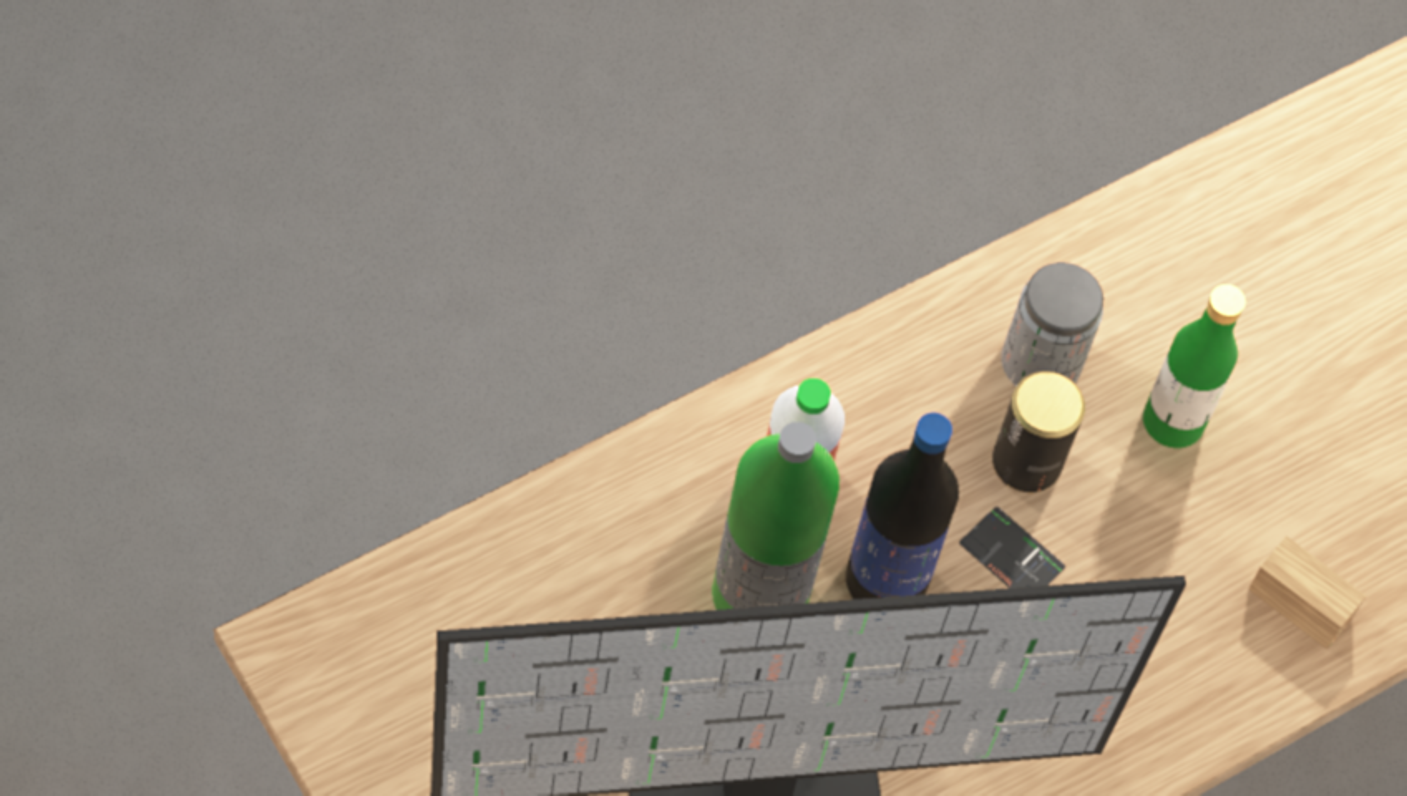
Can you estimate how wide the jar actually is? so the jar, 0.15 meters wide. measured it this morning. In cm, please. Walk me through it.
Physical size ~ 15.0 cm (your figure)
Answer: 15.0 cm
